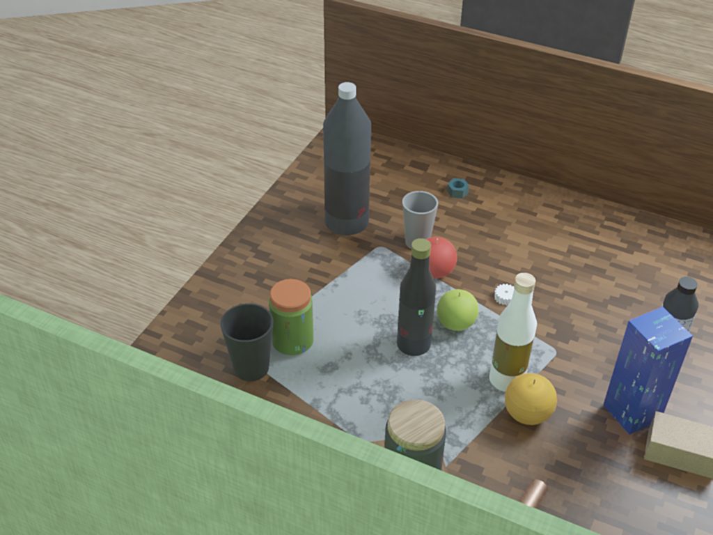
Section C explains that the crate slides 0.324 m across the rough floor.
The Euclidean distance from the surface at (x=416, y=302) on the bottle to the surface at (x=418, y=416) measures 0.306 m.
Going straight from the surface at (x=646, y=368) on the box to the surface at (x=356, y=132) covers 0.65 m.
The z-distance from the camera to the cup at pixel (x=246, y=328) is 1.582 m.
